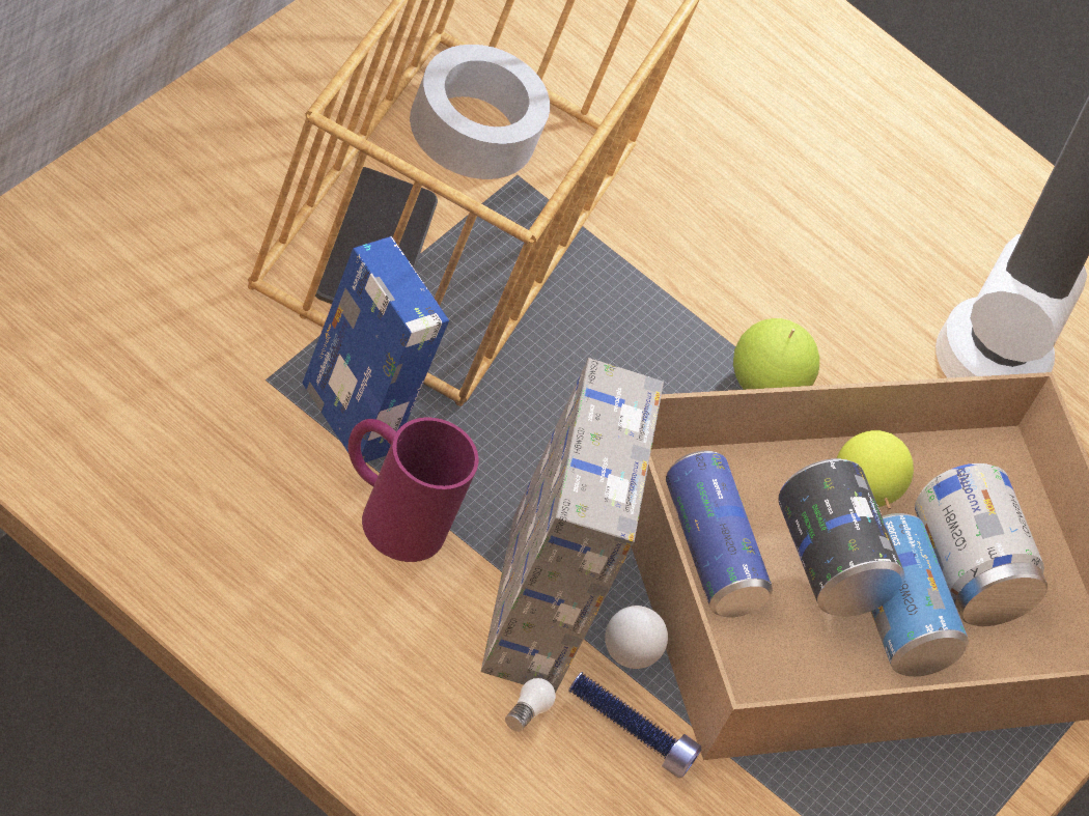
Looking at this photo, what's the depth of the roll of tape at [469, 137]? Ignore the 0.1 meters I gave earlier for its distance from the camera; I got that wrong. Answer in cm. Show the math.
Actual span ≈ 11.1 cm
Endpoints: (419, 87), (540, 136)
Apparent span = √((540 − 419)² + (136 − 87)²) = 131 px
Focal length ≈ 3610 px
Distance from the camera = focal length × actual span ÷ apparent span = 3610 × 11.1 ÷ 131 = 305.9 cm
